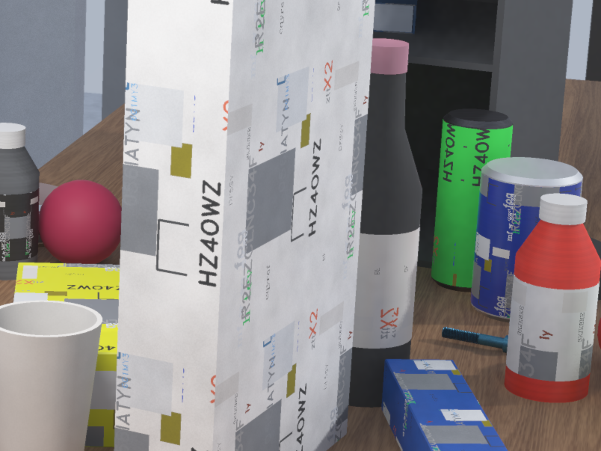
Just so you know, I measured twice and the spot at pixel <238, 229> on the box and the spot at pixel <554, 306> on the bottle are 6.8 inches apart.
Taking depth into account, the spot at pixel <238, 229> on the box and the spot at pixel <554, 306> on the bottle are 6.8 inches apart.
